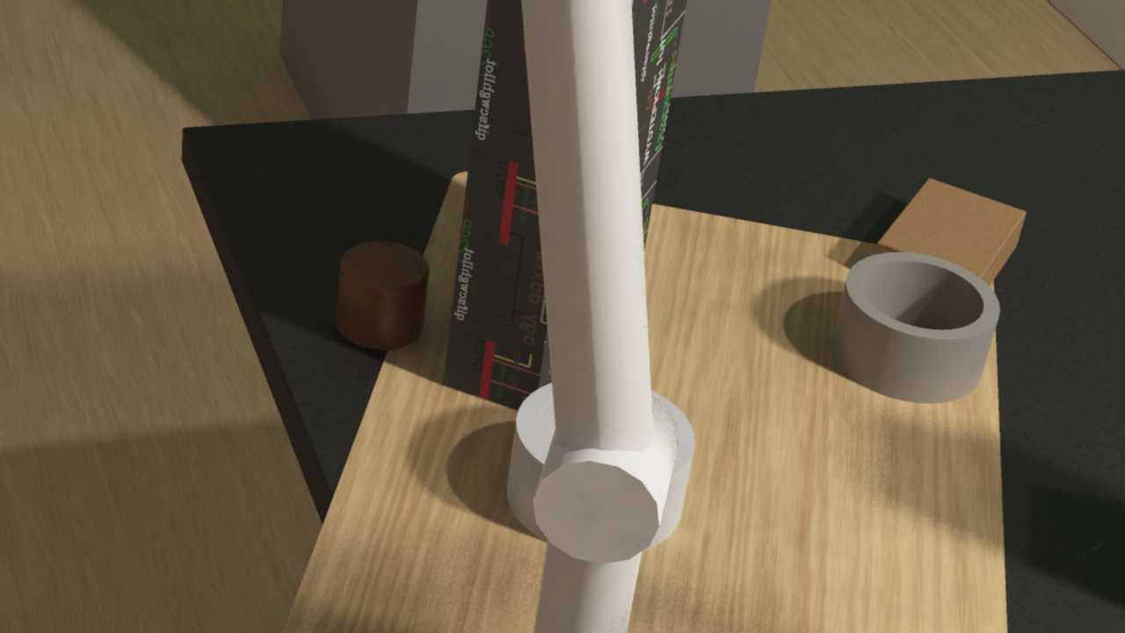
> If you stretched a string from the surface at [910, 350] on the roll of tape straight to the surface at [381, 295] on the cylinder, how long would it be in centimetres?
32 cm.
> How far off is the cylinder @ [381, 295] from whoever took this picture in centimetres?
131 cm.
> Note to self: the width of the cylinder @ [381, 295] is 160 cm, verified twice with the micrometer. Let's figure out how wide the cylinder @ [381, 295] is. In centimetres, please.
That 160 cm doesn't fit this picture. I'd estimate 5 cm.
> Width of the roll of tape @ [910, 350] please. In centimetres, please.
9 cm.
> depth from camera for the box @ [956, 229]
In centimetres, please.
147 cm.
